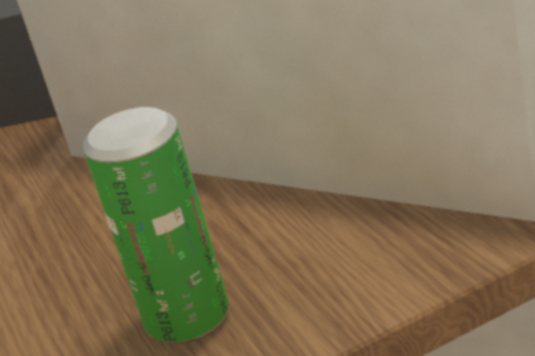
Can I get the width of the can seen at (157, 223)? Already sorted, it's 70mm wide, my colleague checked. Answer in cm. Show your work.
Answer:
Physical size = 7.0 cm (as stated)
So the width is 7.0 cm.
